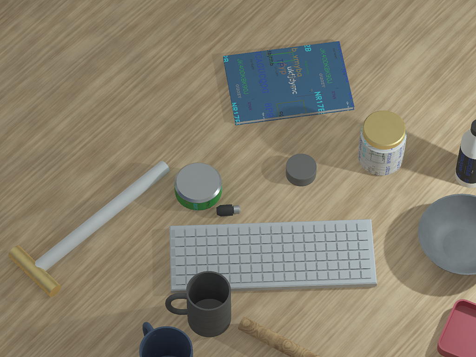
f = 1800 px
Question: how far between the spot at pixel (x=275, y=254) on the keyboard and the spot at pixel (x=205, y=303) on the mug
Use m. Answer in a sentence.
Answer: It's about 0.15m.

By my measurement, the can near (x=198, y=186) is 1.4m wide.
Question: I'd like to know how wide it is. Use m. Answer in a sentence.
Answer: 1.4m can't be right. It looks like about 0.08m.

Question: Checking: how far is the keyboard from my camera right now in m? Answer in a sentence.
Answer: I'd estimate 3.16m.

